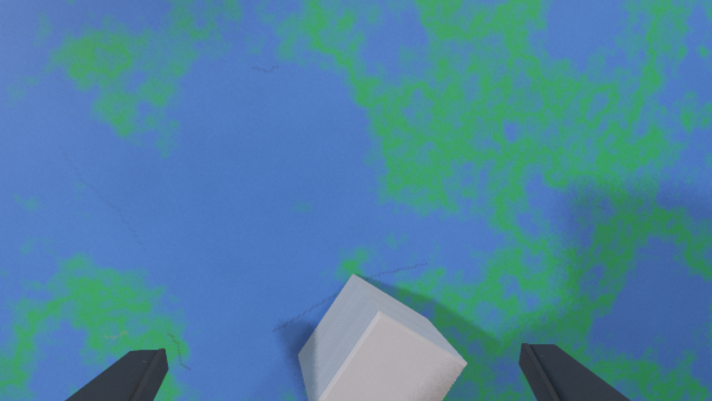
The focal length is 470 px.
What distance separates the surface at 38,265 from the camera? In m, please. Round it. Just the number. 0.12
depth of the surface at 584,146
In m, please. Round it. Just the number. 0.14
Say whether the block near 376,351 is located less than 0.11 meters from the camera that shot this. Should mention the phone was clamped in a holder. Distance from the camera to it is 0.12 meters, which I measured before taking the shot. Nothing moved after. nope
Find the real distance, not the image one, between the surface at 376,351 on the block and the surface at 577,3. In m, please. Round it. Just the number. 0.12
